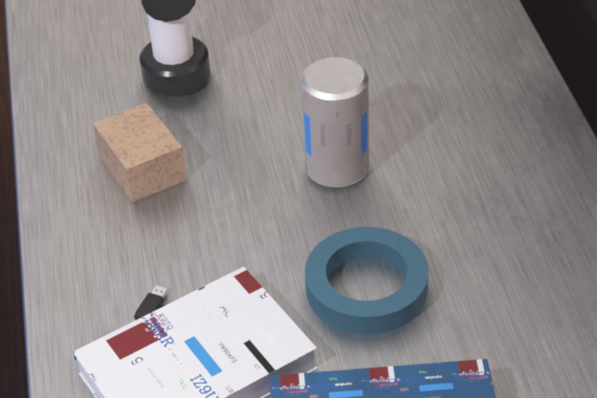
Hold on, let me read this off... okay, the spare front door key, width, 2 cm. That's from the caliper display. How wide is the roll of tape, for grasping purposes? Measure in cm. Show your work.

Depth ≈ 122.1 cm
Endpoints: (305, 280), (428, 280)
Size in the image = 428 - 305 = 123 px
Focal length ≈ 1320 px
True size = depth × size in the image / focal length = 122.1 × 123 / 1320 = 11.4 cm
